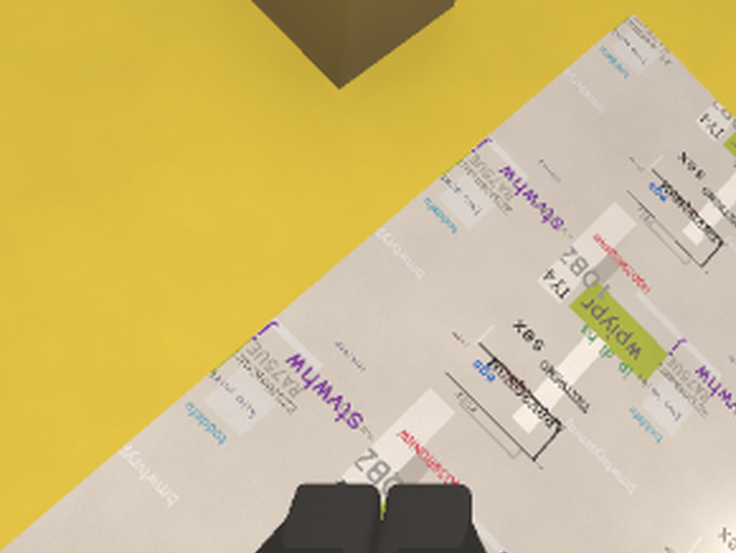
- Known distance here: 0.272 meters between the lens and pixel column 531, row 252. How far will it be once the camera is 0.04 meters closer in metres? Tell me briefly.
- That comes to 0.232 meters.
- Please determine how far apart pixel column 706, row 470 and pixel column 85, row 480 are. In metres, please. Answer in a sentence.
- In the real scene, pixel column 706, row 470 and pixel column 85, row 480 are separated by 0.234 meters, point to point.
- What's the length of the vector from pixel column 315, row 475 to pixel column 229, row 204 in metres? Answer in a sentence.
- Pixel column 315, row 475 and pixel column 229, row 204 are 0.107 meters apart.
